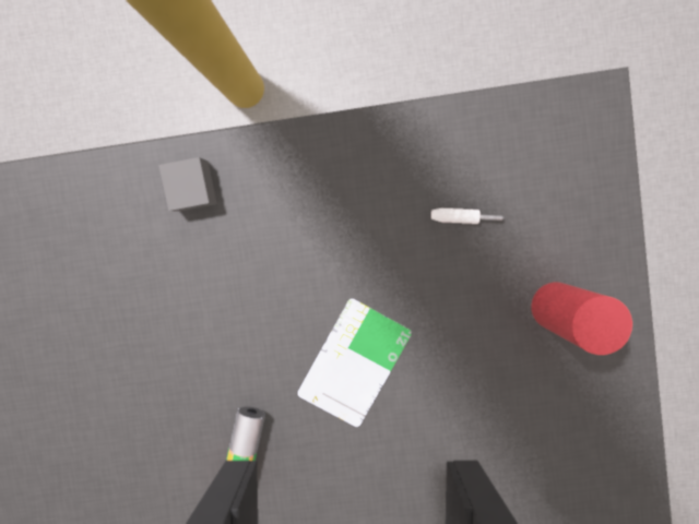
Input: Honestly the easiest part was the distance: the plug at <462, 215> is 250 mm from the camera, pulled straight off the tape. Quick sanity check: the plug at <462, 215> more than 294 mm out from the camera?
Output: No
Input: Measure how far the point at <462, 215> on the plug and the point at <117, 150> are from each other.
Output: 188 mm
